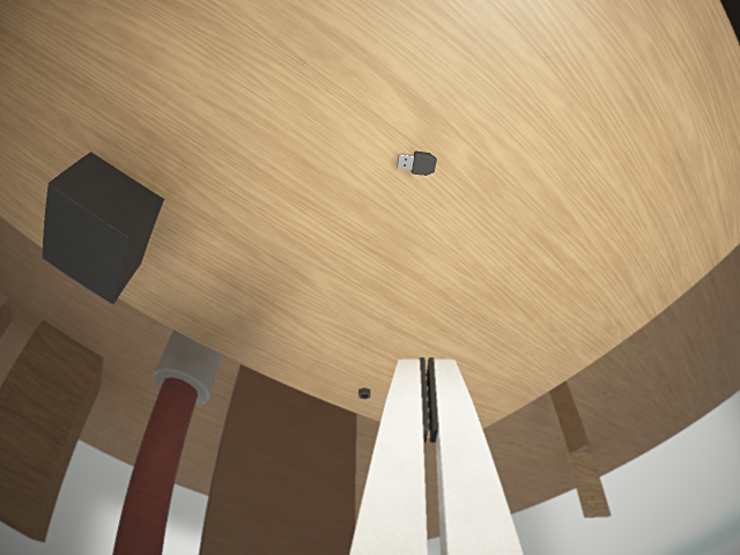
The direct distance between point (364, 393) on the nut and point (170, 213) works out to 32.6 cm.
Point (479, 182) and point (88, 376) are 241.3 cm apart.
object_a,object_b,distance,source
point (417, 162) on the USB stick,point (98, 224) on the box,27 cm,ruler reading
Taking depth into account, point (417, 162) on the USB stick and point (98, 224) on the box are 27 cm apart.
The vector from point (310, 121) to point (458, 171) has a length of 12.8 cm.
